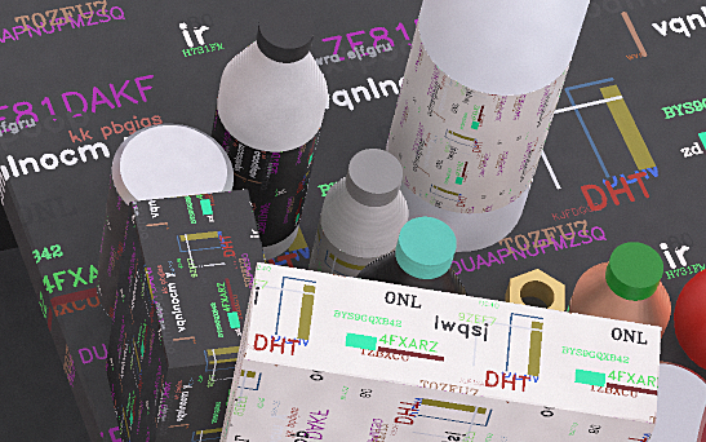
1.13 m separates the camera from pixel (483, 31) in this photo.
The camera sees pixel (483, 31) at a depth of 1.13 m.
